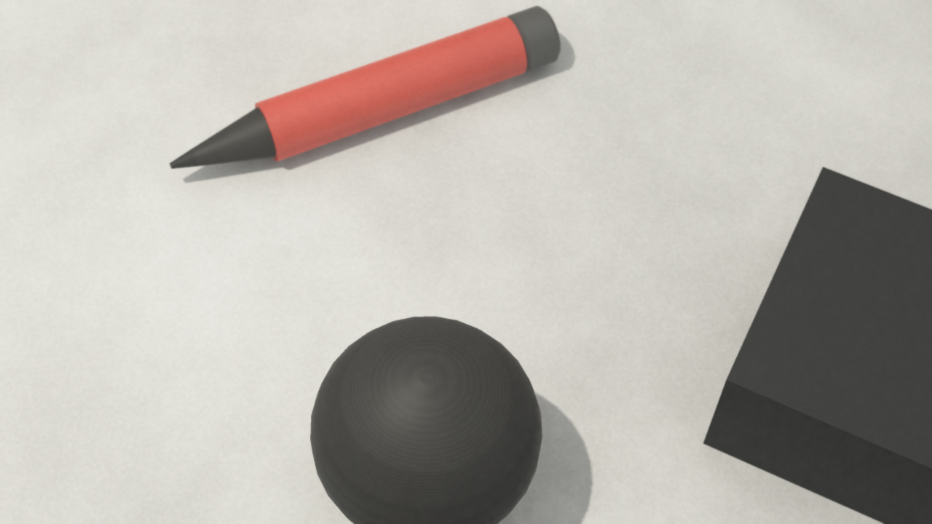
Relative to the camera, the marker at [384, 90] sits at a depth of 0.308m.
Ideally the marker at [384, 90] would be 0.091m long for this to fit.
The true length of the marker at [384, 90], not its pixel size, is 0.086m.
